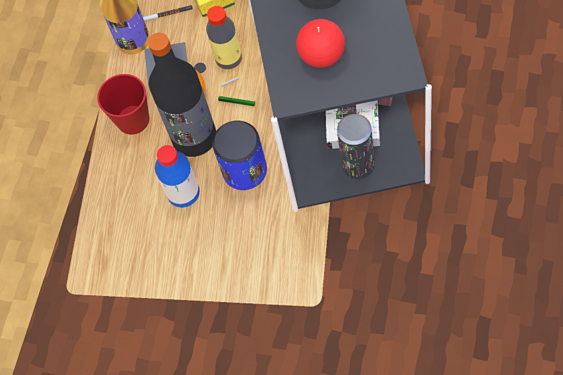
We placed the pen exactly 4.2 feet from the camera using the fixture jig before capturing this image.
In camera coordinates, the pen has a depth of 4.2 feet.
